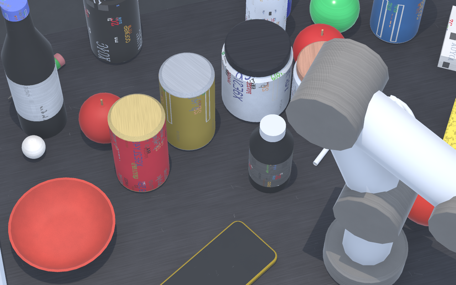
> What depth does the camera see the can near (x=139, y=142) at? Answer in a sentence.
Seen from the camera, the can near (x=139, y=142) lies at a depth of 46.4 inches.
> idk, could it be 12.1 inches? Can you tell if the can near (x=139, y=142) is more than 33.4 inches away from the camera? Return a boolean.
true
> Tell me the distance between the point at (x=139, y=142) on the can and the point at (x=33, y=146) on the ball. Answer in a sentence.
A string stretched from the point at (x=139, y=142) on the can to the point at (x=33, y=146) on the ball would measure 6.7 inches.
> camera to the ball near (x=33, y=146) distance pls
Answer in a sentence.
Seen from the camera, the ball near (x=33, y=146) lies at a depth of 50.4 inches.
